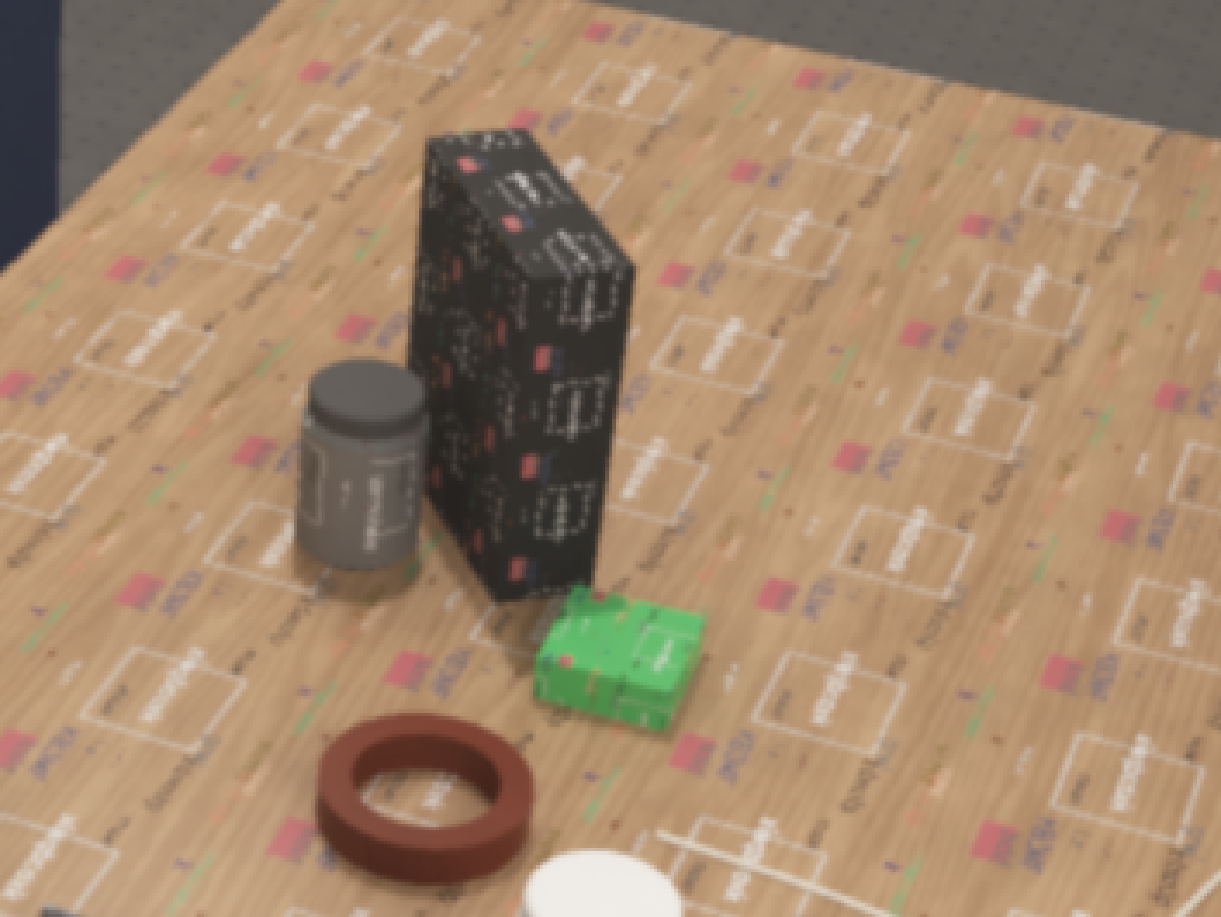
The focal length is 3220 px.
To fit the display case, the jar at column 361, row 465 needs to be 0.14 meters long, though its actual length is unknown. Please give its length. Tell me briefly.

0.12 meters or so.

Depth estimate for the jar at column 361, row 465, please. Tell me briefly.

1.76 meters from the camera.

